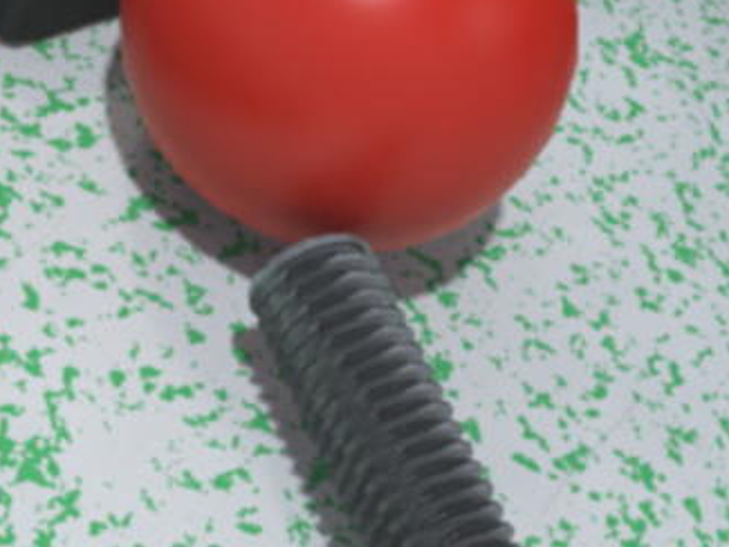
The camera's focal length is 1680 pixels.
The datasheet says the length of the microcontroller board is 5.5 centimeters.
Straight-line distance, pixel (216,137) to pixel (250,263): 3.4 centimeters.
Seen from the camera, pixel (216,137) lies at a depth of 23.8 centimeters.
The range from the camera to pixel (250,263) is 26.7 centimeters.
